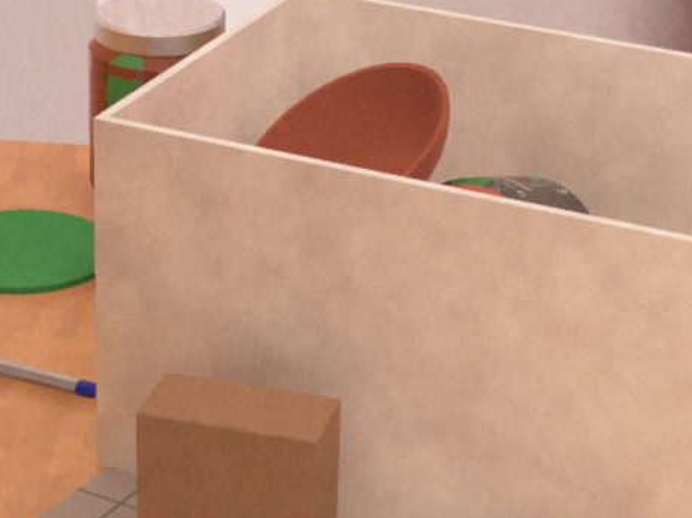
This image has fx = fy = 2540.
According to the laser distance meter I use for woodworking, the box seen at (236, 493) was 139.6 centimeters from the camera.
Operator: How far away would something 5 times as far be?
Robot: 698 centimeters
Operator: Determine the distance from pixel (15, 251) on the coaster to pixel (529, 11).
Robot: About 440.9 centimeters
